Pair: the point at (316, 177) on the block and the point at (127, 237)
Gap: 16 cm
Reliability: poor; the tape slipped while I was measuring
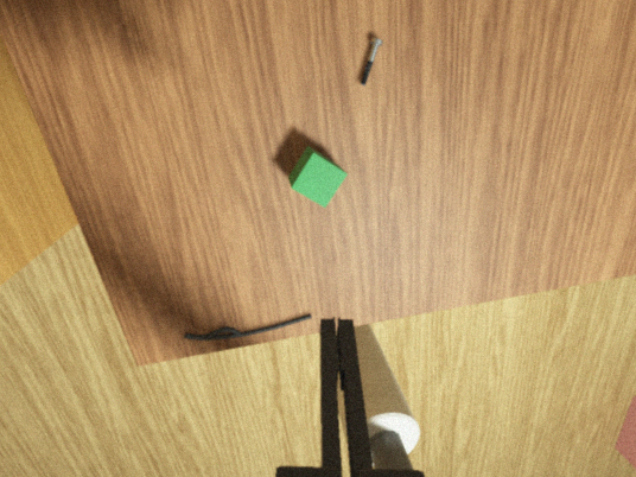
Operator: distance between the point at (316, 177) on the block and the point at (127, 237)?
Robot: Around 17.1 cm
